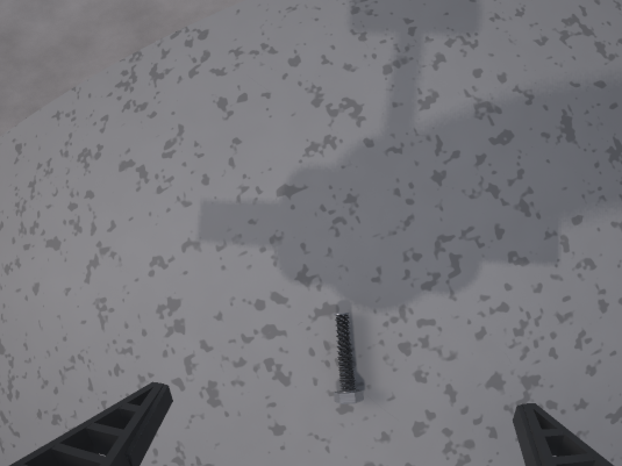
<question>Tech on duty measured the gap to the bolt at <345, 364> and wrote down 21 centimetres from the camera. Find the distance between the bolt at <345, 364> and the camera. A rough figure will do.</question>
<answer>21 centimetres, as you mentioned.</answer>
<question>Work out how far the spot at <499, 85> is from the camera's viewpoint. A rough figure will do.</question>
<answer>That's 23 centimetres.</answer>
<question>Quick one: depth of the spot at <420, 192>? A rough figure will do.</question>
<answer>It's 23 centimetres away.</answer>
